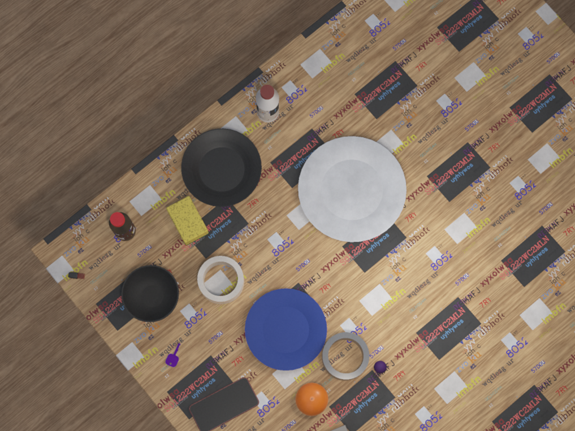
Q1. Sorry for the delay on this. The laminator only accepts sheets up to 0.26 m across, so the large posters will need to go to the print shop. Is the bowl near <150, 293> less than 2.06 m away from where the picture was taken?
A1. no

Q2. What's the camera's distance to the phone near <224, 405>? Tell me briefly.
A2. About 2.68 m.

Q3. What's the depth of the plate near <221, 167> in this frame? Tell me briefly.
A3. Around 2.78 m.

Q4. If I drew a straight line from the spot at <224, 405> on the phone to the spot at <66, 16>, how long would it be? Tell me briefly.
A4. About 1.44 m apart.

